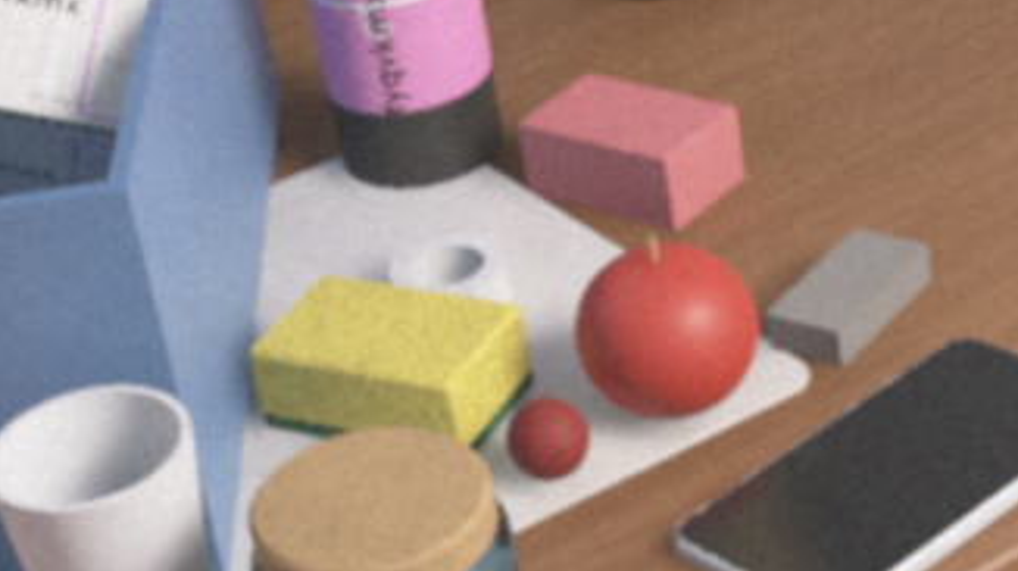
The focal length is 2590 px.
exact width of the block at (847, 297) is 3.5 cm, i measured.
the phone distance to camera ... 90.4 cm
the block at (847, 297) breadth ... 3.5 cm
